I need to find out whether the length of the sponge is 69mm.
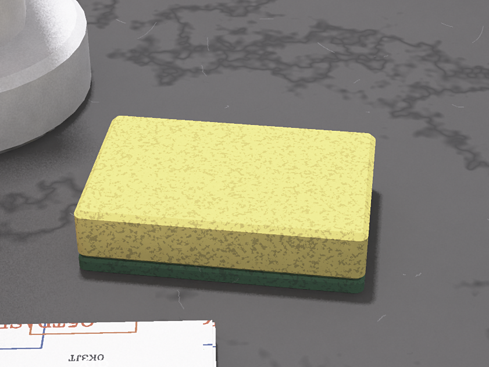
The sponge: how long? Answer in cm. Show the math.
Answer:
Depth ≈ 42.2 cm
Edges: (83, 191), (369, 214)
Size in the image = sqrt((369 - 83)^2 + (214 - 191)^2) = 287 px
Focal length ≈ 1180 px
Physical size = depth * size in the image / focal length = 42.2 * 287 / 1180 = 10.3 cm
